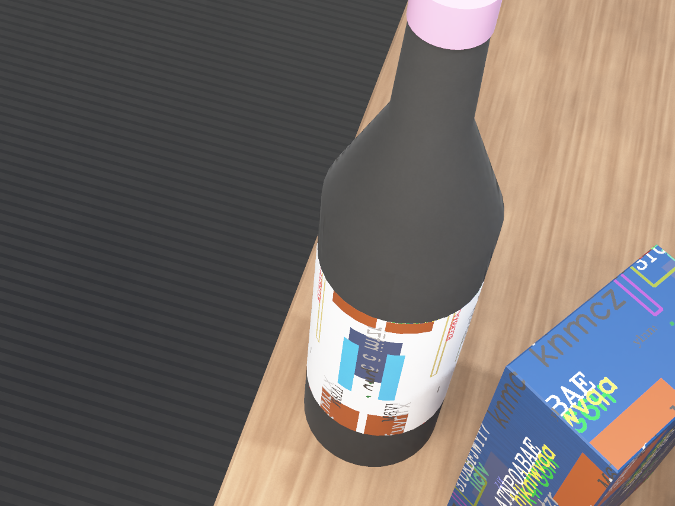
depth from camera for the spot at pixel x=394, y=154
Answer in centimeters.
36.7 centimetres
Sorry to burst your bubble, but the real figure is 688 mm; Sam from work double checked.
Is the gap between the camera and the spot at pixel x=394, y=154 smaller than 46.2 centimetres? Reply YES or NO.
NO
